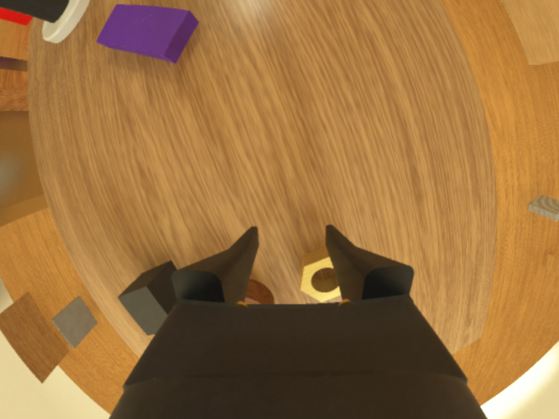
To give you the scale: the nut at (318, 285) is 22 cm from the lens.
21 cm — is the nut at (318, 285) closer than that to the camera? Nope
